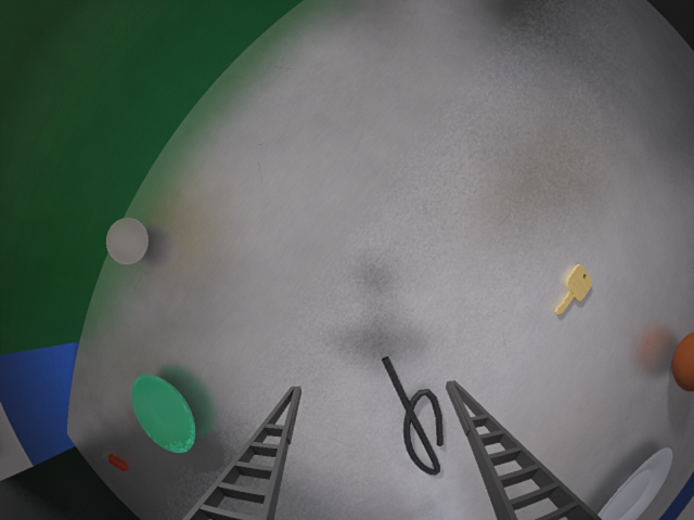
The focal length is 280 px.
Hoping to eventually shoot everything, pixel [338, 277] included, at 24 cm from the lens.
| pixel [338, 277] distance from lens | 18.5 cm. |
